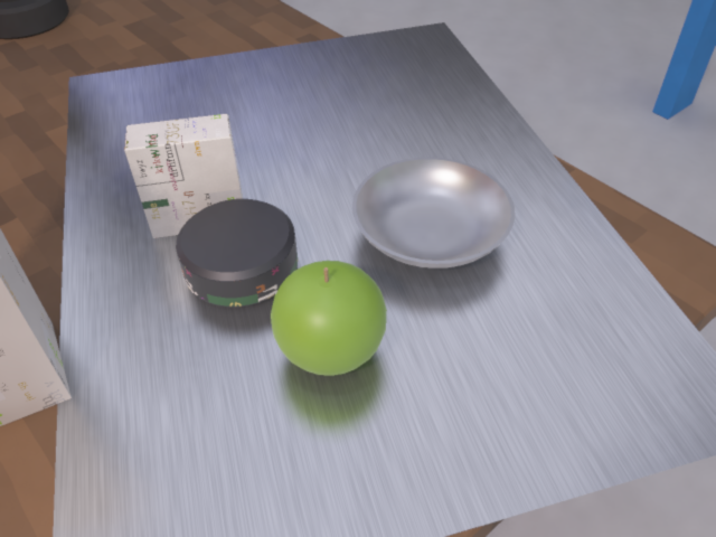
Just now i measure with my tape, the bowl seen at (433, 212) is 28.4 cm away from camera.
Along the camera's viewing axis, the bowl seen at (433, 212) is 28.4 cm out.
